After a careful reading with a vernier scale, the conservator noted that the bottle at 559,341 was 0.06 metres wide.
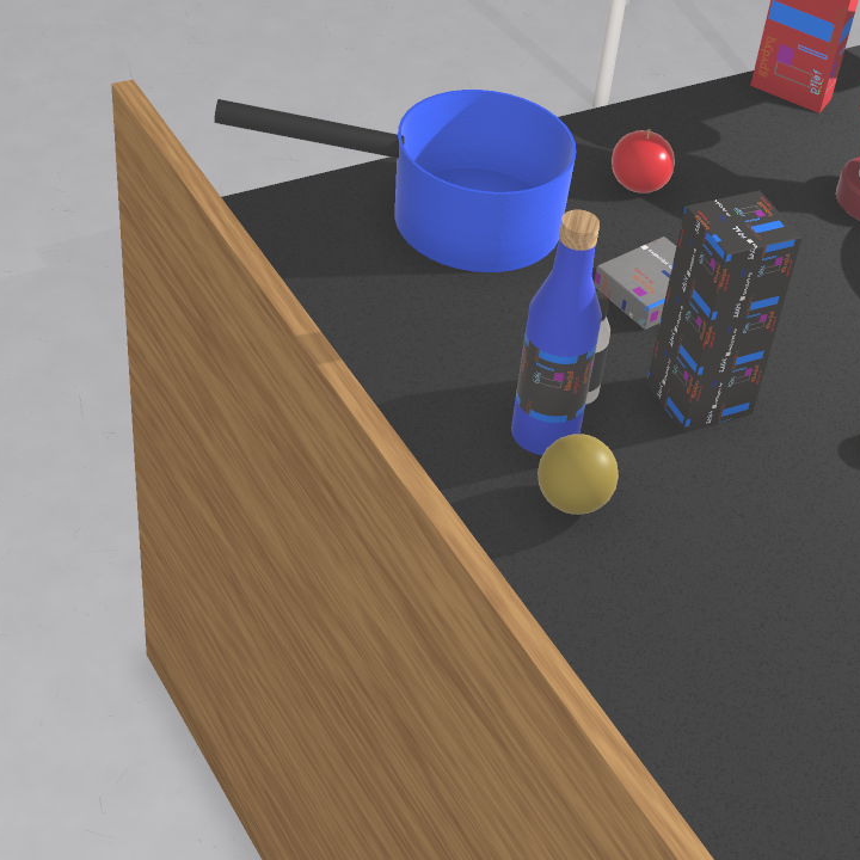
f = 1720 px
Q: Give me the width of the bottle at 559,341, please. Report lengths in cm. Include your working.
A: Physical size = 6.0 cm (your figure)
There's nothing to calculate: the width is 6.0 cm.
